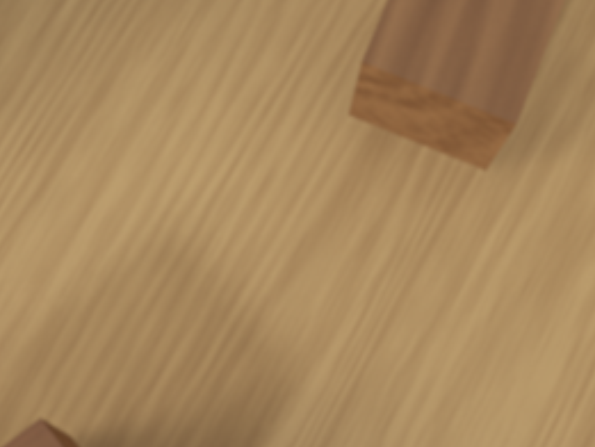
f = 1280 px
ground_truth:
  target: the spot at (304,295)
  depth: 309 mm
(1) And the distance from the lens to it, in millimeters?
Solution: 309 millimetres
